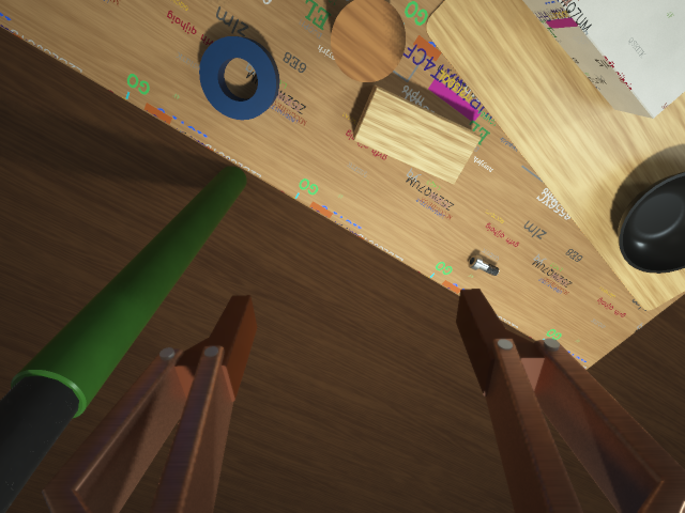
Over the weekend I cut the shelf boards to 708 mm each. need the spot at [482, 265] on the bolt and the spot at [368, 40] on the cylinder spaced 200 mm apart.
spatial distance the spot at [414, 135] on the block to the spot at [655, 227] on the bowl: 268 mm
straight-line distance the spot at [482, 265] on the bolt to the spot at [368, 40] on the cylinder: 247 mm
